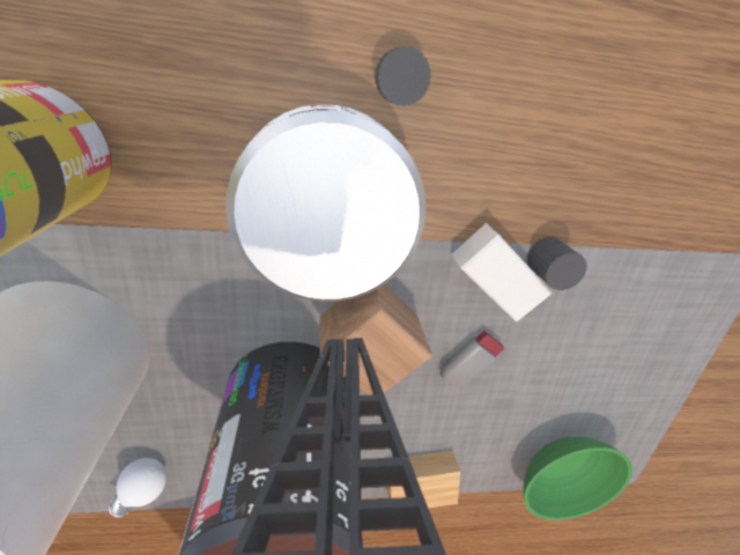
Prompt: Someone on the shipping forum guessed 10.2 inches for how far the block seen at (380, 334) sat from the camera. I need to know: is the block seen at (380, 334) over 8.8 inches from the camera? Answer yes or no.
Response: no

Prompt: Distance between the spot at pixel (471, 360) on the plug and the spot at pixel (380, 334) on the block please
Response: about 3.2 inches

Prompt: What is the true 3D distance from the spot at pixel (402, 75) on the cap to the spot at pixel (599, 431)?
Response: about 11.8 inches

